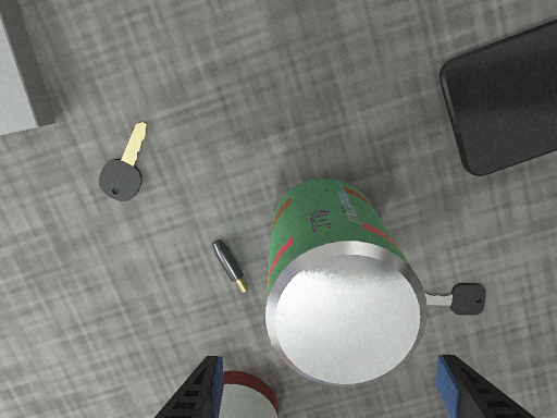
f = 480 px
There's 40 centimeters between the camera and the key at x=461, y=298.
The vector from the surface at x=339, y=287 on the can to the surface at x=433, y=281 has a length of 19 centimeters.
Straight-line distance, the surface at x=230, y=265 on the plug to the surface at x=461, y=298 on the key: 19 centimeters.
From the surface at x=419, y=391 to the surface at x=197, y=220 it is 25 centimeters.
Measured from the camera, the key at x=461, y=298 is 40 centimeters away.
